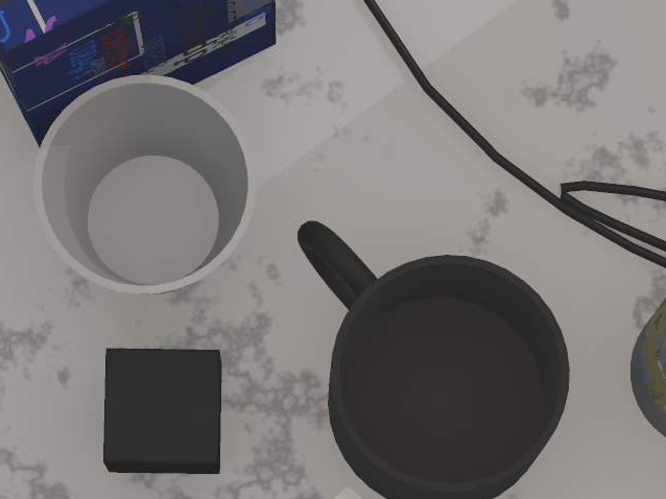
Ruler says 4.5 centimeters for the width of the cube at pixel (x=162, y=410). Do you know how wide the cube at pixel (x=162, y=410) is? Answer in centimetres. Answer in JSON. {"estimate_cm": 4.5}
